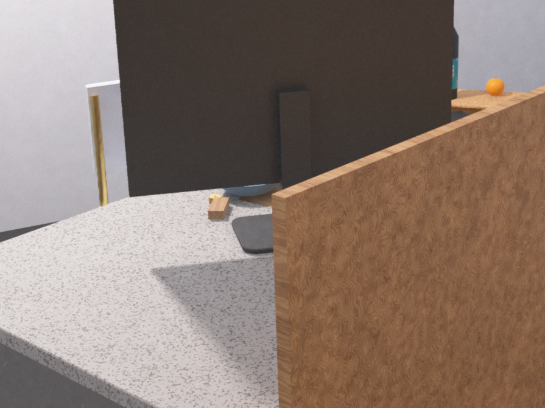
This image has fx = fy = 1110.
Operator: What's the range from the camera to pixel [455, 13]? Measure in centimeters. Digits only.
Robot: 520
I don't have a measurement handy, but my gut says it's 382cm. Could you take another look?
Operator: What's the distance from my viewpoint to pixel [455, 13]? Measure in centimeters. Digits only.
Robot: 520
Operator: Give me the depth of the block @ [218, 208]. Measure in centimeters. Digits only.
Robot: 218
